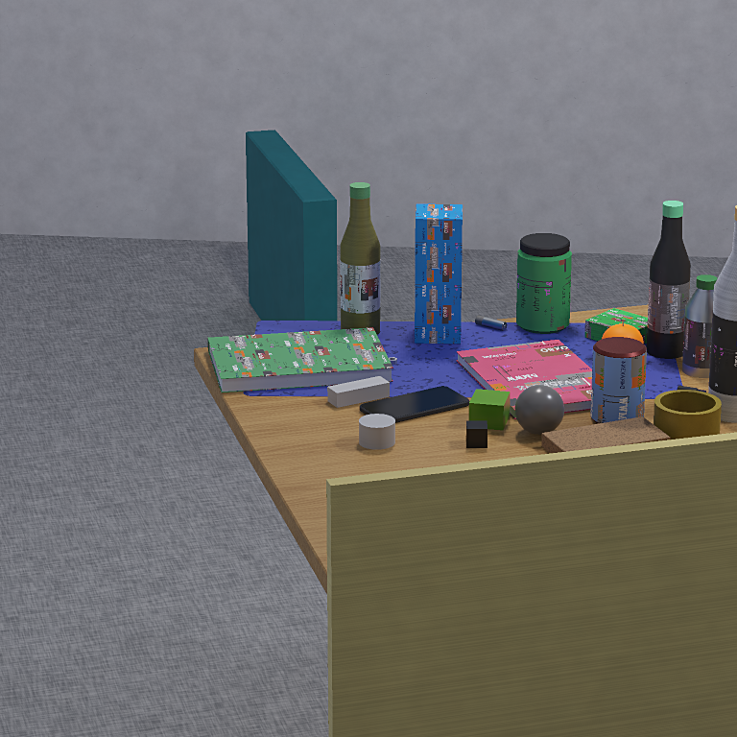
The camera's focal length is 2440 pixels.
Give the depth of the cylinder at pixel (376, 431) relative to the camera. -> 3.27 m
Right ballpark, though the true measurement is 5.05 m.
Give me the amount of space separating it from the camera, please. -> 5.05 m
